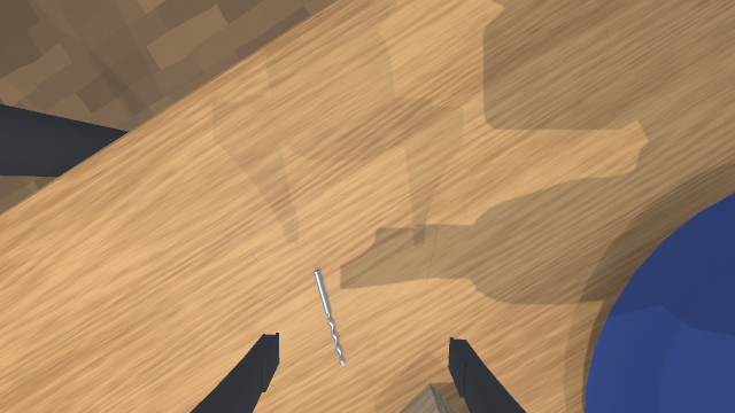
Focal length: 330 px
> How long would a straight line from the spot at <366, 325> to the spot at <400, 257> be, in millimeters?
42 millimetres
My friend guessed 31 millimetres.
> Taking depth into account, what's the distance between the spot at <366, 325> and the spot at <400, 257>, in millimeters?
42 millimetres
